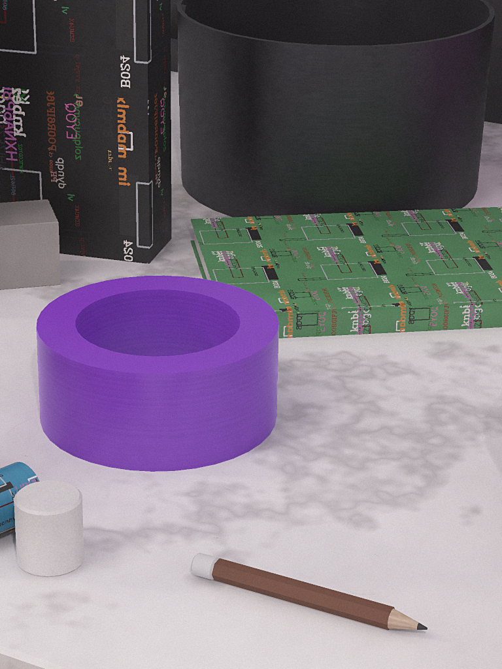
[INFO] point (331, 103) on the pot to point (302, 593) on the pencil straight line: 41 centimeters.
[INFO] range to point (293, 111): 99 centimeters.
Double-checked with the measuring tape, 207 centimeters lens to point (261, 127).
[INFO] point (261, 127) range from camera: 207 centimeters.
